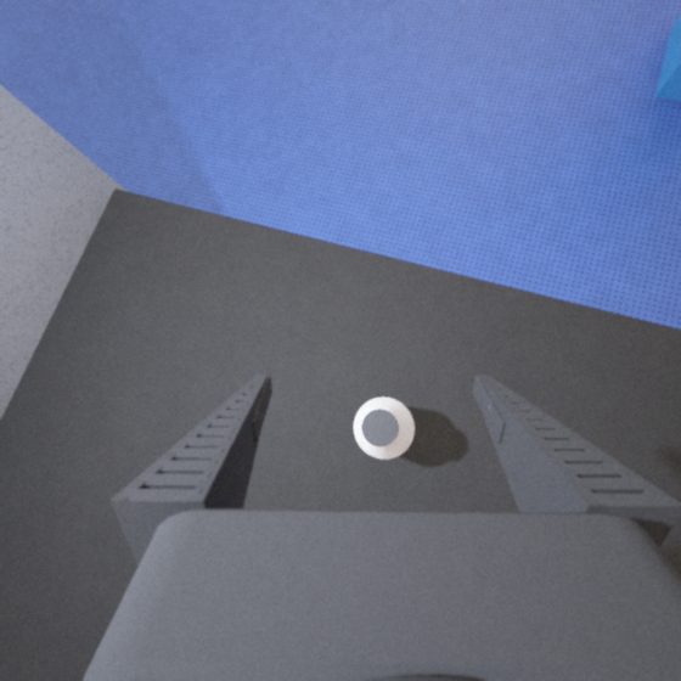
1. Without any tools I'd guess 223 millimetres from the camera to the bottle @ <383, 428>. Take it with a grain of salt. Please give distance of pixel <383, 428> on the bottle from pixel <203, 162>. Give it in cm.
179 cm
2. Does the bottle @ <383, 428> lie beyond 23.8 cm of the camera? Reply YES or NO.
YES
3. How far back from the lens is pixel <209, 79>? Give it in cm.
181.8 cm
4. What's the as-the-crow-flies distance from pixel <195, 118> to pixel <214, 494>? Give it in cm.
212.1 cm
